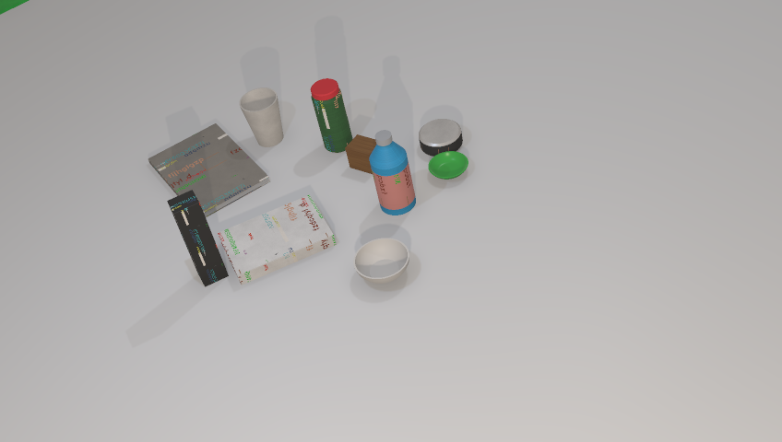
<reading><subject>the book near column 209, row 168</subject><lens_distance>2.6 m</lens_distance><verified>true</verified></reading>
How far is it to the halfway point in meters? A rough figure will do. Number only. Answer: 1.3
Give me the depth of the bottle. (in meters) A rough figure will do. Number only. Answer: 2.3
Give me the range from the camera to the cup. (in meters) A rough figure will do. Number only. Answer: 2.6
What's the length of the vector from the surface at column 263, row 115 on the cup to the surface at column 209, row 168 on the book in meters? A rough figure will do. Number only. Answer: 0.2
